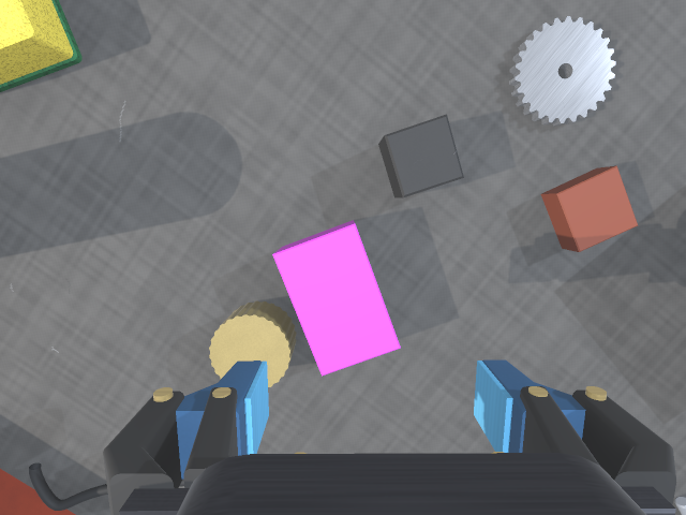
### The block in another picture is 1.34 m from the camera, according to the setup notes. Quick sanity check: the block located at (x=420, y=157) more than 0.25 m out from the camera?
No.

